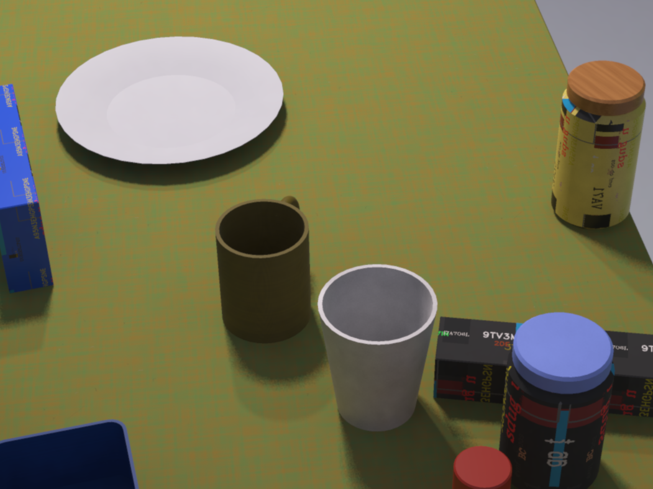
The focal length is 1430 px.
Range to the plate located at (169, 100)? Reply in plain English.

About 135.1 centimetres.

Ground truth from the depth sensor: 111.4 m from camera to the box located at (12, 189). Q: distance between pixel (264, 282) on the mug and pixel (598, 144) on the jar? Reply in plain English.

roughly 29.4 centimetres

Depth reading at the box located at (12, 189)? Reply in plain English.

I think there's been a mix-up: it looks like 111.4 centimetres, not 111.4 m.

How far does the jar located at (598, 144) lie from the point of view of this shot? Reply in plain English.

Looks like 113.9 centimetres.

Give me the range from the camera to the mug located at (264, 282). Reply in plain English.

It's roughly 106.1 centimetres from the lens.

